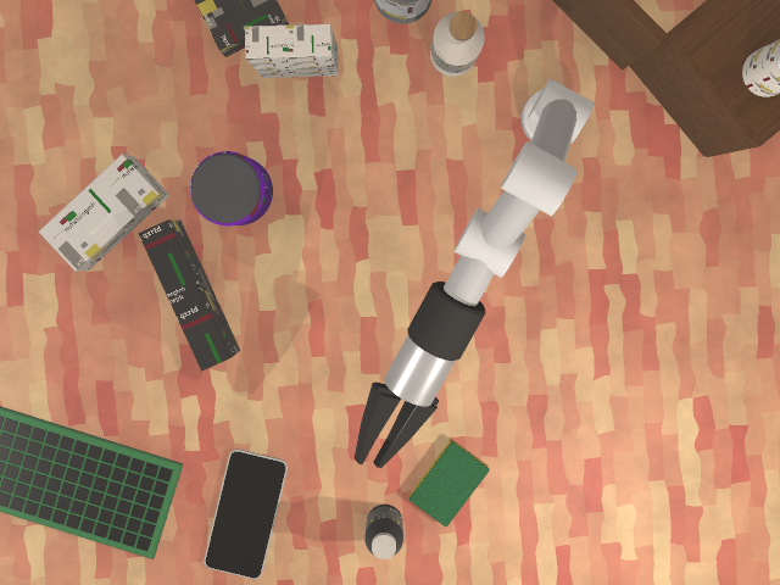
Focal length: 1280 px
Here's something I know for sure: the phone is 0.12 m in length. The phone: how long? 0.12 m
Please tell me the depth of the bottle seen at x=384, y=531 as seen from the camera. 1.18 m
